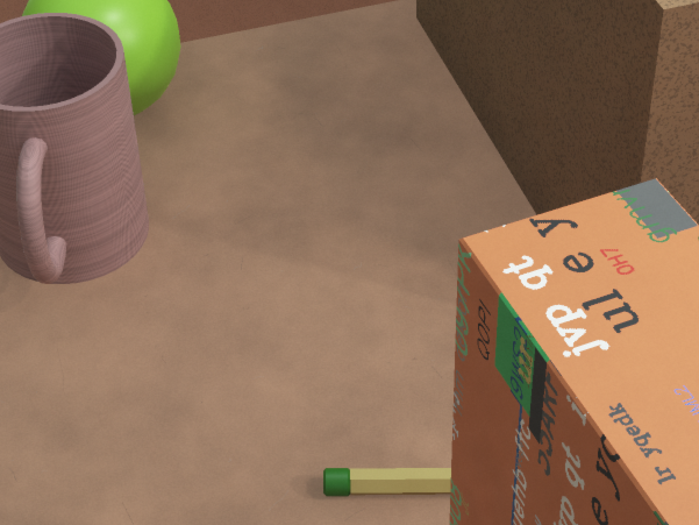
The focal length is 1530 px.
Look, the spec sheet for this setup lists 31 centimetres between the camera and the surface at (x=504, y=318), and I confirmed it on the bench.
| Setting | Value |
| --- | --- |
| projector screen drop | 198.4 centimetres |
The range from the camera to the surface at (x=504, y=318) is 31 centimetres.
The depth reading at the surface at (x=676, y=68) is 45.4 centimetres.
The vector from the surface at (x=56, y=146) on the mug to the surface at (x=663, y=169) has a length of 20.2 centimetres.
